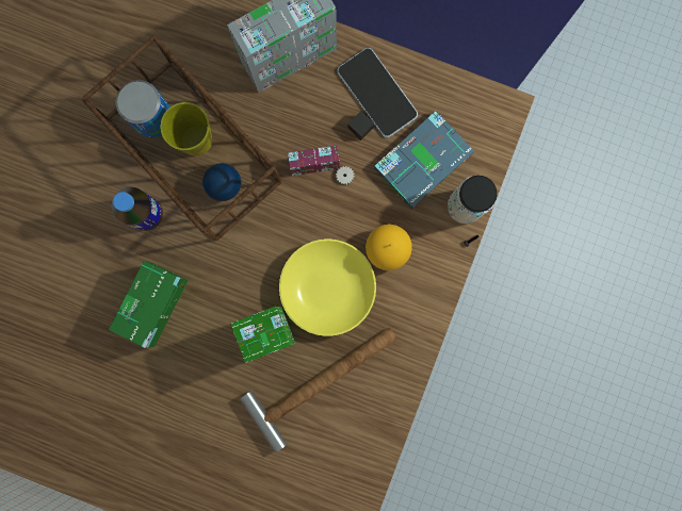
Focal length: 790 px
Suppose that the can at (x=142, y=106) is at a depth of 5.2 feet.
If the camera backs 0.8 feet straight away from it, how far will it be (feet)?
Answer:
6 feet
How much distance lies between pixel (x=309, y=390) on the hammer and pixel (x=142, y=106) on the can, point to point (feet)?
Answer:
2.2 feet
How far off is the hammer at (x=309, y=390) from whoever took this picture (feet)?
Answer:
5.4 feet
